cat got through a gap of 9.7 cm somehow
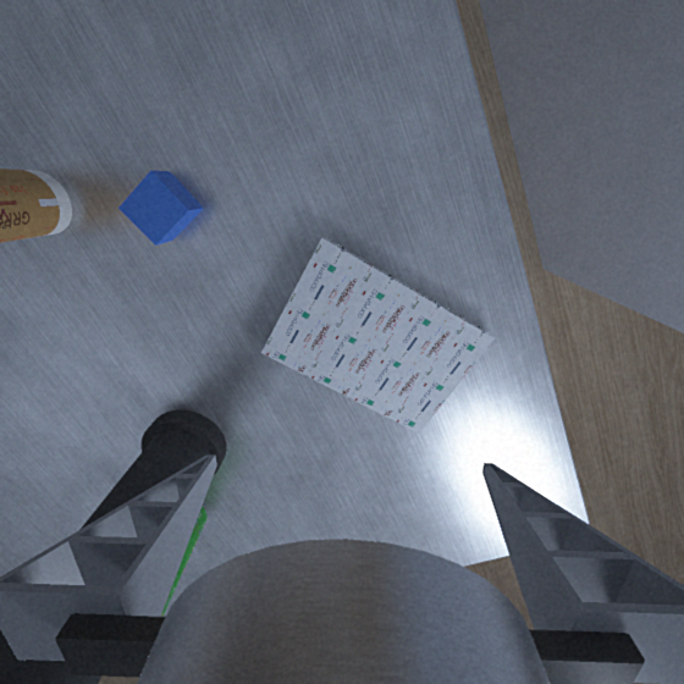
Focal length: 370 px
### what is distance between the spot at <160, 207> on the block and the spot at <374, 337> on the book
21.2 cm

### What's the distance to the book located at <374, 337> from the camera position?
35.4 cm

